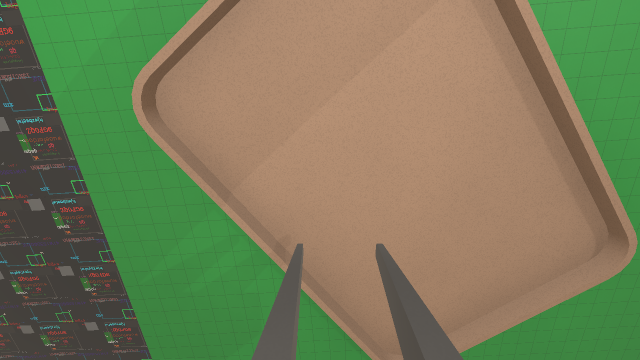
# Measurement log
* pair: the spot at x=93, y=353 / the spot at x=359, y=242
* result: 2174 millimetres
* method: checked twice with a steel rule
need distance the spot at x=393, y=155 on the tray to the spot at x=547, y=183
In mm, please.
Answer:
It comes to 150 millimetres.
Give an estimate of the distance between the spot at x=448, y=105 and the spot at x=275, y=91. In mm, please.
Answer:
Straight line: 149 millimetres.
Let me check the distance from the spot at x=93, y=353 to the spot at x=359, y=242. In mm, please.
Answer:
From what you told me, 2174 millimetres.
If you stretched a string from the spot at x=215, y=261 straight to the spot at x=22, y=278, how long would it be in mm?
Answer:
I get 1920 millimetres.
